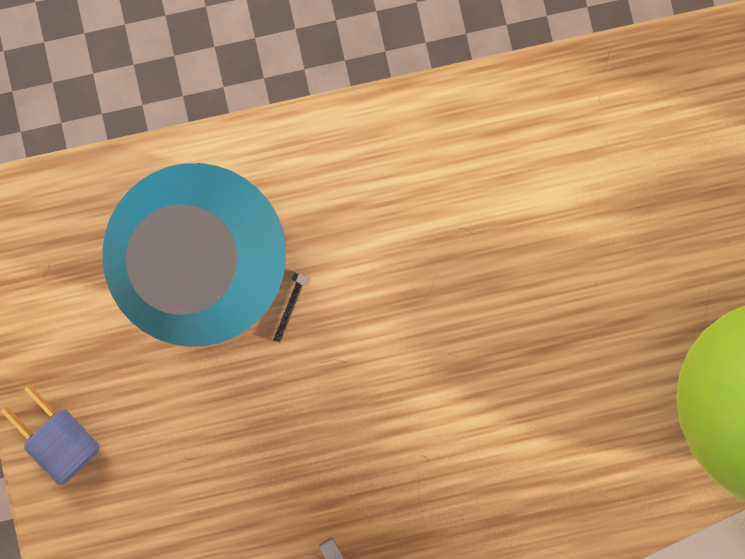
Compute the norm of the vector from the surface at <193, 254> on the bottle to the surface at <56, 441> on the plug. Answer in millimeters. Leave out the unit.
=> 173
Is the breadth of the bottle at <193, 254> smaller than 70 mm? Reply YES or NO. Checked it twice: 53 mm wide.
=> YES
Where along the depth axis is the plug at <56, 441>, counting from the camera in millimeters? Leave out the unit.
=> 423
